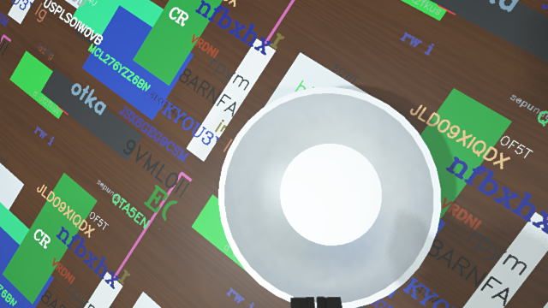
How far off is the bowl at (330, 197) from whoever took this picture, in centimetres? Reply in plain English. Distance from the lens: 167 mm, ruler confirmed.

The stated value is 16.7 centimetres.

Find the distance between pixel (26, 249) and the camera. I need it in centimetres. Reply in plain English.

It's 20.9 centimetres away.

